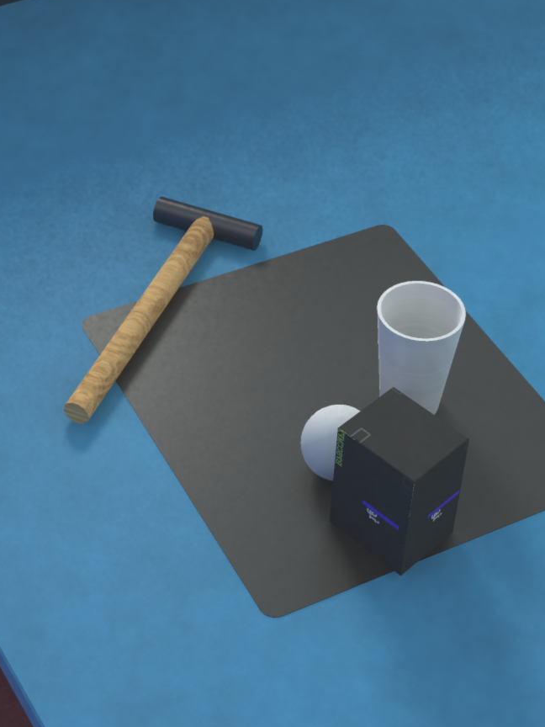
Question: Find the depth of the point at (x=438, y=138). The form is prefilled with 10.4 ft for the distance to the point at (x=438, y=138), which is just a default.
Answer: Roughly 5.9 ft from the viewpoint.

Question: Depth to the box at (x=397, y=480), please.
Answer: Around 4.2 ft.

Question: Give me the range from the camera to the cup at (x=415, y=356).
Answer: It's roughly 4.6 ft from the lens.

